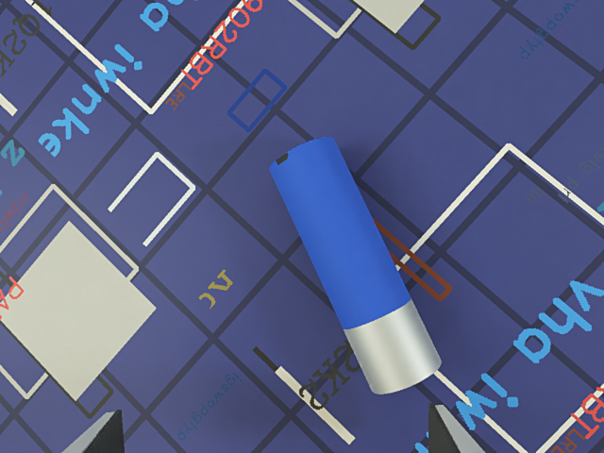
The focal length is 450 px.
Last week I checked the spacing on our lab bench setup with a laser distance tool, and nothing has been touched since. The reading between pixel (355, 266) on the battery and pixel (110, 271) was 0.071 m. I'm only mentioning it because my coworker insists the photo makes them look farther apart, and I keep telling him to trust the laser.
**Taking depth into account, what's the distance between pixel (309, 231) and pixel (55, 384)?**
roughly 0.087 m

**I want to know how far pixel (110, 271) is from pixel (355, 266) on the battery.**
0.071 m

